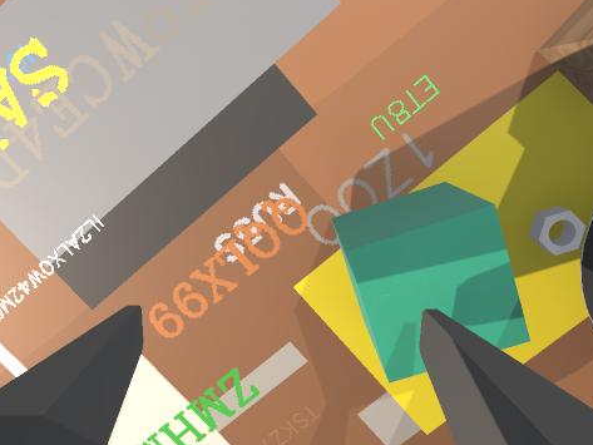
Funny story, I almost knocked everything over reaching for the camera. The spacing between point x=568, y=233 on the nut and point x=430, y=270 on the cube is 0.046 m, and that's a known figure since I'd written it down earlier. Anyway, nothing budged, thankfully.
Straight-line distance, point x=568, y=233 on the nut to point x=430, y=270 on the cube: 0.046 m.
